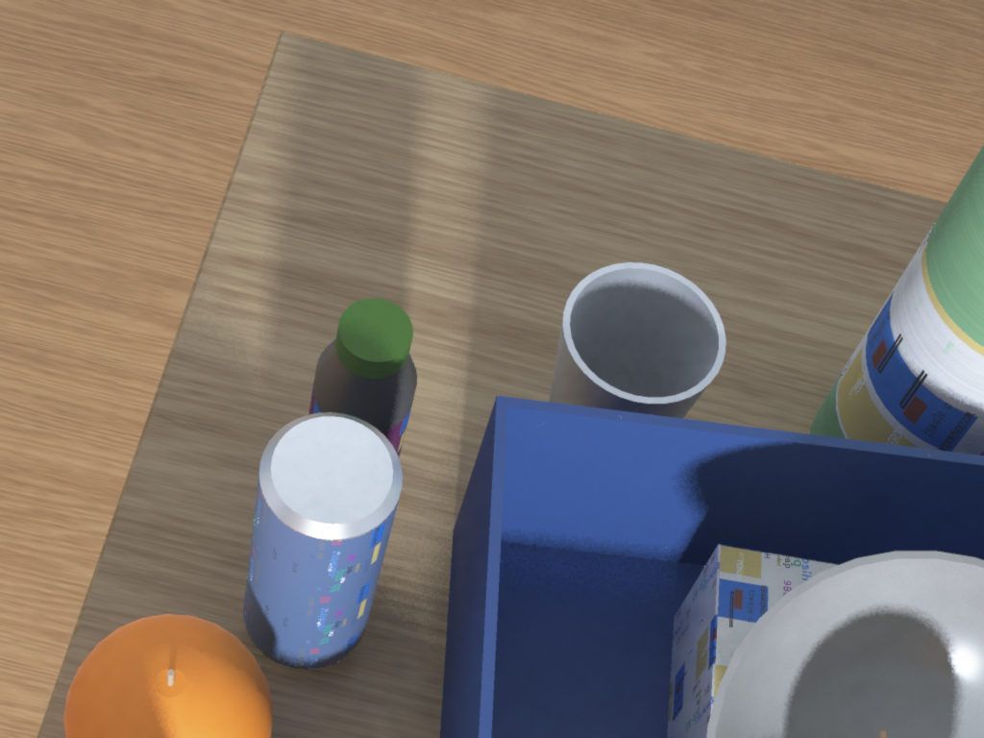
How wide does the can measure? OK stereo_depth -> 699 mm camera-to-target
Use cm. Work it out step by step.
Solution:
Distance from the camera ≈ 69.9 cm (your figure)
Edges: (252, 524), (384, 557)
Span in the image = √((384 - 252)² + (557 - 524)²) = 136 px
Focal length ≈ 1840 px
Actual span = distance from the camera × span in the image / focal length = 69.9 × 136 / 1840 = 5.2 cm
